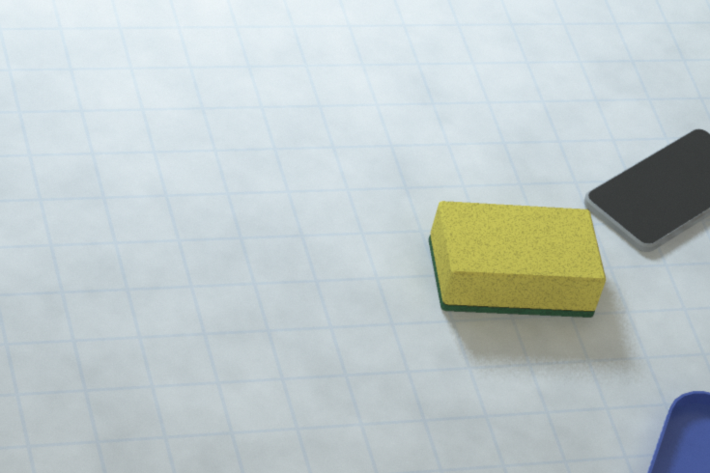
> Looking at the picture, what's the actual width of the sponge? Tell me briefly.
Around 0.08 meters across.
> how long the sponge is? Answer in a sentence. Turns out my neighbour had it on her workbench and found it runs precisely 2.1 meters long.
2.1 meters can't be right. It looks like about 0.12 meters.
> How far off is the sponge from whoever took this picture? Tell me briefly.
Somewhere near 1.97 meters.
